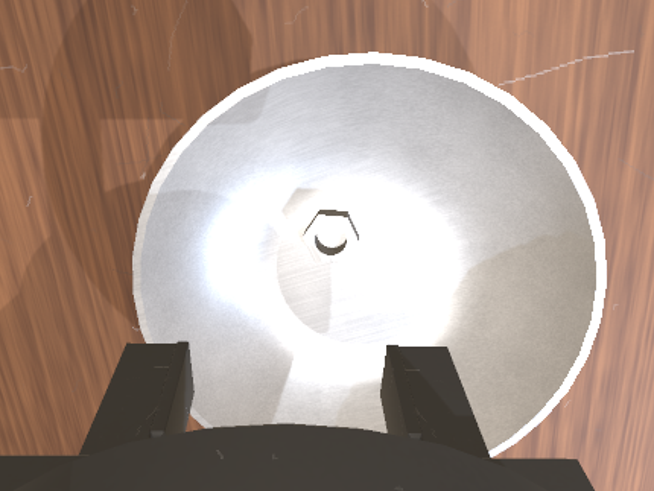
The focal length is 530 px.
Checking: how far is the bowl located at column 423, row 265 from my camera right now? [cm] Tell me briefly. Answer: Looks like 22.2 centimeters.
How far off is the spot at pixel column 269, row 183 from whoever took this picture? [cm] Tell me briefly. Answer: Looks like 21.1 centimeters.
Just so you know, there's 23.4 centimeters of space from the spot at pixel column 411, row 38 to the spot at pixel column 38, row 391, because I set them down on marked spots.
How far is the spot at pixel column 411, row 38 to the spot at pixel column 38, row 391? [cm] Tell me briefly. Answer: 23.4 centimeters
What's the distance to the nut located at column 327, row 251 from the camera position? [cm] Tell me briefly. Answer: Depth: 21.4 centimeters.
